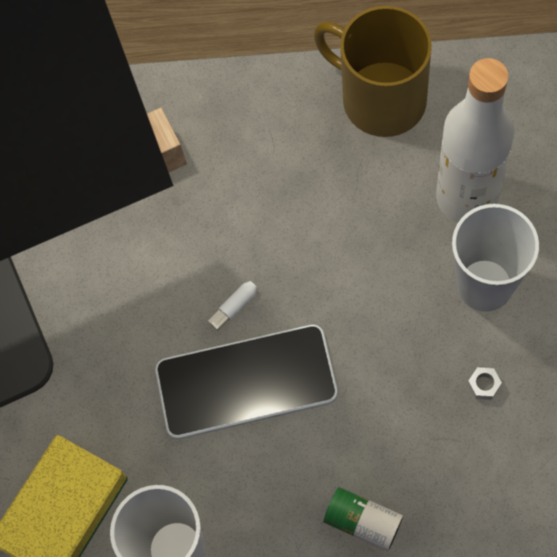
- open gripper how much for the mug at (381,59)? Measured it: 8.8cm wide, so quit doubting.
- 8.8cm
